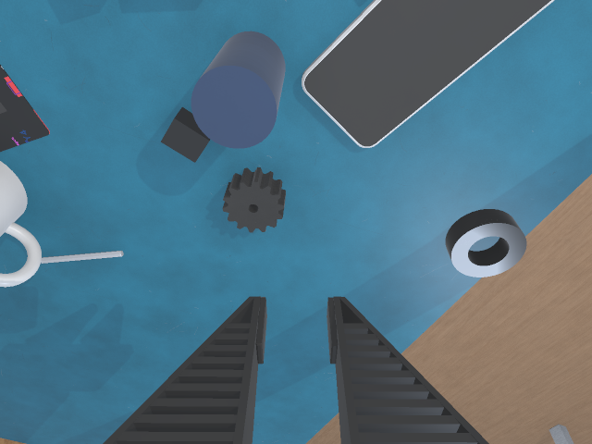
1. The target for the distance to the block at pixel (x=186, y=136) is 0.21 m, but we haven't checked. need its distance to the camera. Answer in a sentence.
Seen from the camera, the block at pixel (x=186, y=136) lies at a depth of 0.277 m.
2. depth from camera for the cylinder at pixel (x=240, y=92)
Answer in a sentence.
The camera is separated from the cylinder at pixel (x=240, y=92) by 0.202 m.
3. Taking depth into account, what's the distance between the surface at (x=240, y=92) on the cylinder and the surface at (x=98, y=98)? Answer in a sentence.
The Euclidean distance from the surface at (x=240, y=92) on the cylinder to the surface at (x=98, y=98) measures 0.14 m.
